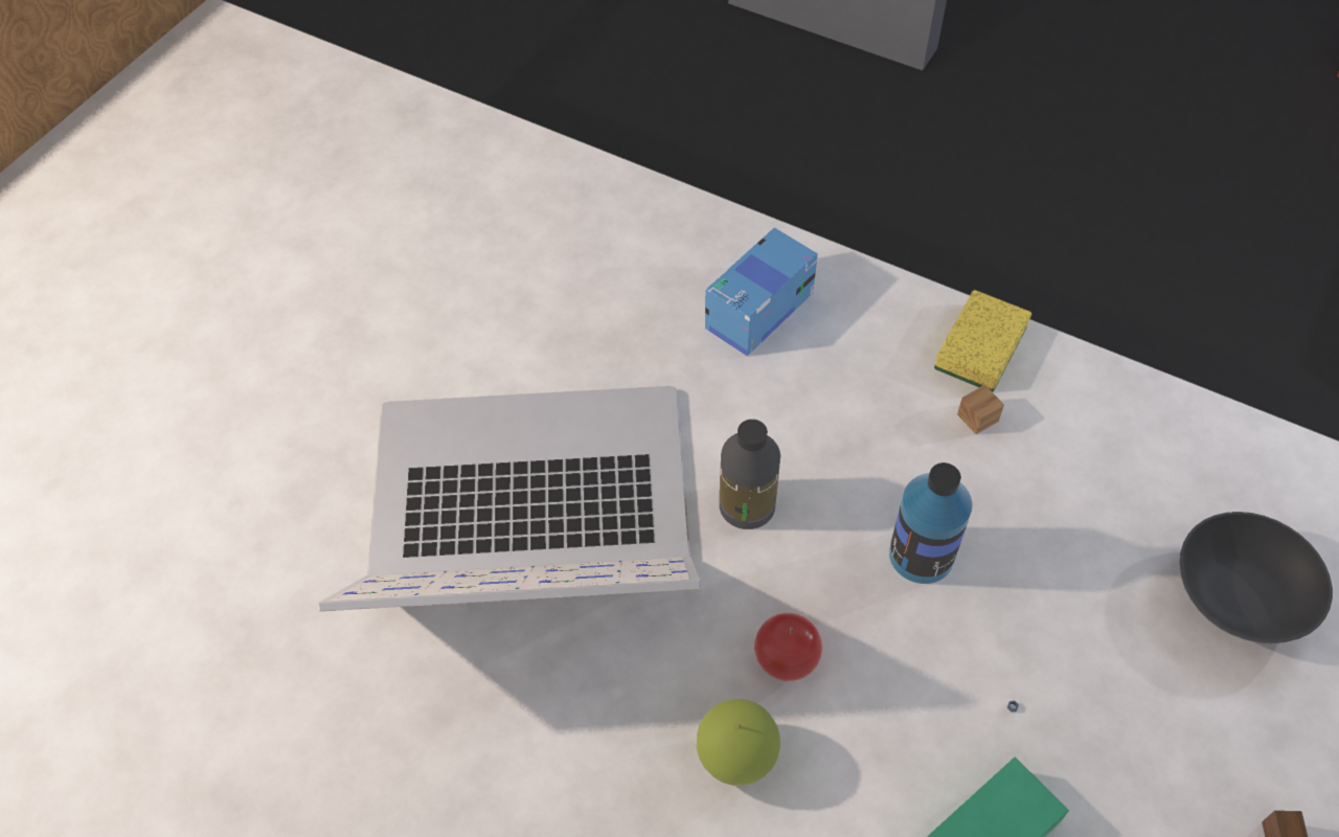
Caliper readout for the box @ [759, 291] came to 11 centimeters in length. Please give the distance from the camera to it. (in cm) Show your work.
Real span ≈ 11.0 cm (your figure)
Endpoints: (714, 334), (805, 246)
Span in the image = √((805 - 714)² + (334 - 246)²) = 127 px
Focal length ≈ 1310 px
Distance from the camera = focal length × real span / span in the image = 1310 × 11.0 / 127 = 113.5 cm
